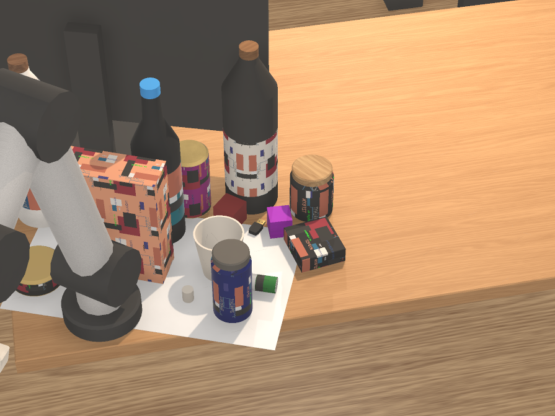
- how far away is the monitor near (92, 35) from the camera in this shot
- 1.96 m.
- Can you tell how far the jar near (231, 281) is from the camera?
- 1.81 m.
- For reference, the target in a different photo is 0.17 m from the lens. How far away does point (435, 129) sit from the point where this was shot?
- 2.22 m.
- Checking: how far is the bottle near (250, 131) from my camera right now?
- 1.94 m.
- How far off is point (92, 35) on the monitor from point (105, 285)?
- 0.43 m.
